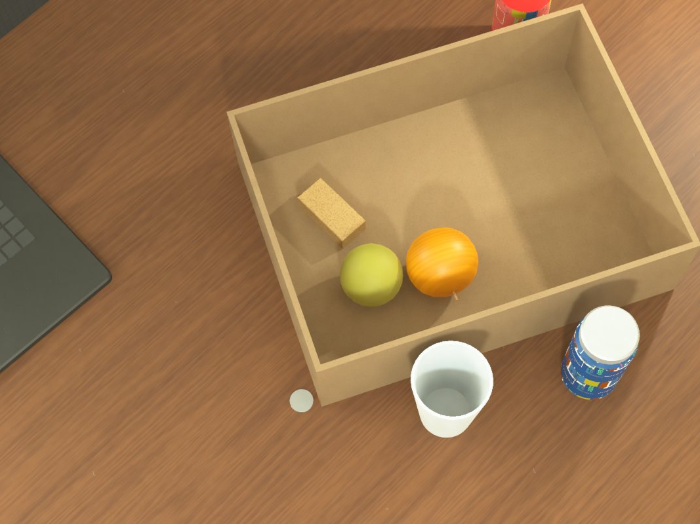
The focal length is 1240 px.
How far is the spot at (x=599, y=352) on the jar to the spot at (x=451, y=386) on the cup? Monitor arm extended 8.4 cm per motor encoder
18.1 cm
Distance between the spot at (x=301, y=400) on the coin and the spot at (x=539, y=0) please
49.4 cm
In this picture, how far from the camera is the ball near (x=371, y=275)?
127.6 cm
